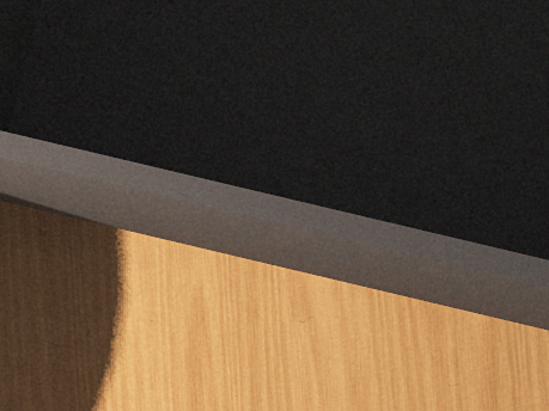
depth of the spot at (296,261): 101 centimetres.
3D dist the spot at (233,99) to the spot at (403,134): 5 centimetres.
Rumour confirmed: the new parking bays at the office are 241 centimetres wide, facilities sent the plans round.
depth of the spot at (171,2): 106 centimetres.
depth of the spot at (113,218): 102 centimetres.
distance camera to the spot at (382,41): 106 centimetres.
